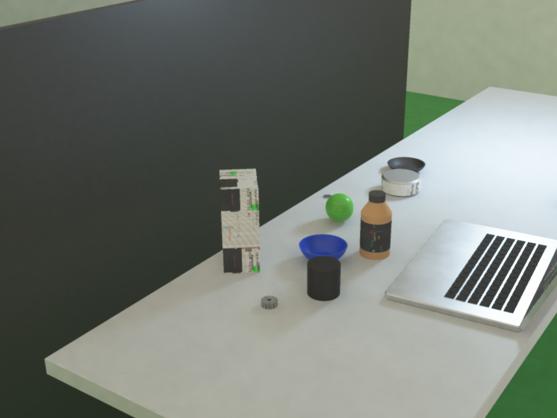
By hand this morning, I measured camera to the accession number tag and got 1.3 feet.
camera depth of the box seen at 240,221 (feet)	4.4
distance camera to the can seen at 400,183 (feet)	5.4
